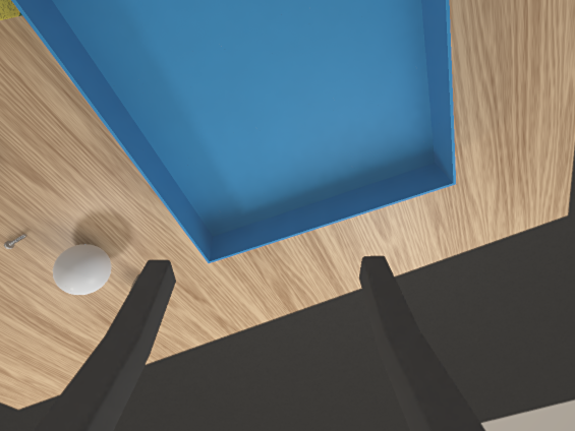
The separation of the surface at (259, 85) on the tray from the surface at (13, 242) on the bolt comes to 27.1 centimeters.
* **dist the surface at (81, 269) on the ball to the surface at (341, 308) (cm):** 151.3
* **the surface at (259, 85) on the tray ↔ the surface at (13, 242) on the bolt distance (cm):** 27.1
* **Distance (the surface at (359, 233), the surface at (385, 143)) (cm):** 10.2
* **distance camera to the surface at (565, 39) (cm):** 23.7
